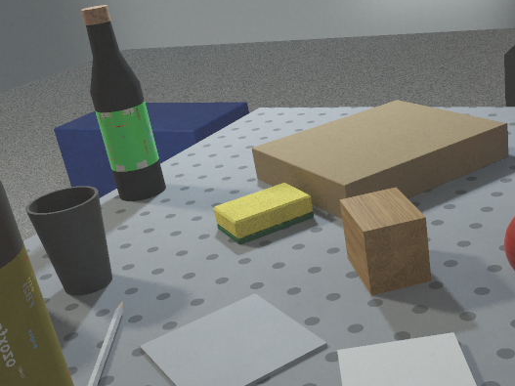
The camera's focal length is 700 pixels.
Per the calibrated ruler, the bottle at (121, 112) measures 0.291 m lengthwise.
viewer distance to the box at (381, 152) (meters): 0.98
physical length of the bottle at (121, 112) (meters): 0.291
